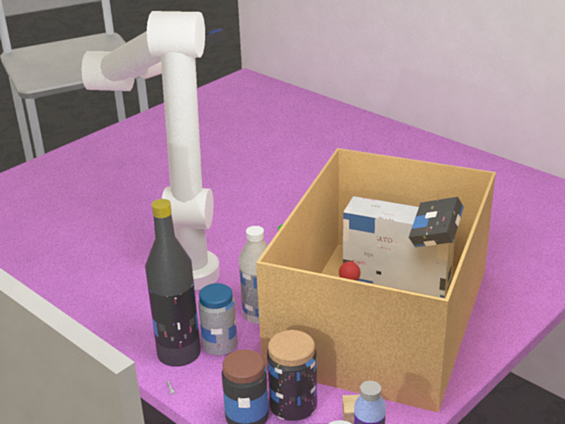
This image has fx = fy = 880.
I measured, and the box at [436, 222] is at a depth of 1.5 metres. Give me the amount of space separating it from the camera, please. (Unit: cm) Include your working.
Depth = 150.0 cm (given)
There's nothing to calculate: the depth is 150.0 cm.
